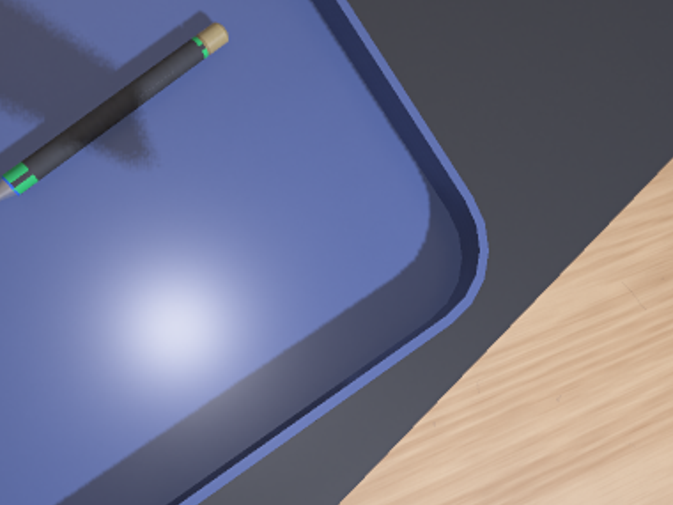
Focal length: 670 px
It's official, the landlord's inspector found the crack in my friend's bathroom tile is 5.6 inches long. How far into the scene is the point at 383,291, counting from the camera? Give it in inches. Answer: About 8.8 inches.
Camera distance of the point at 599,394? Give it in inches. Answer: About 9.3 inches from the camera.
